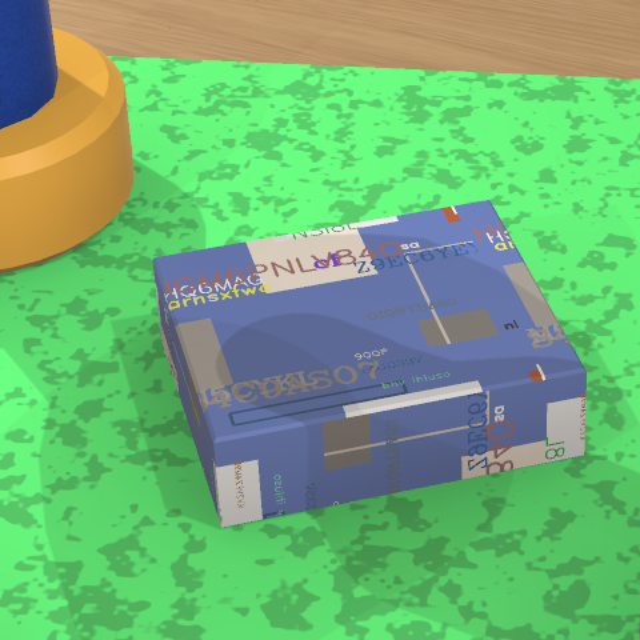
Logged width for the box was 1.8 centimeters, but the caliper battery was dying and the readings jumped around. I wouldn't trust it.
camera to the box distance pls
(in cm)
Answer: 52 centimeters
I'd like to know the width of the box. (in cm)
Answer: 9.2 centimeters
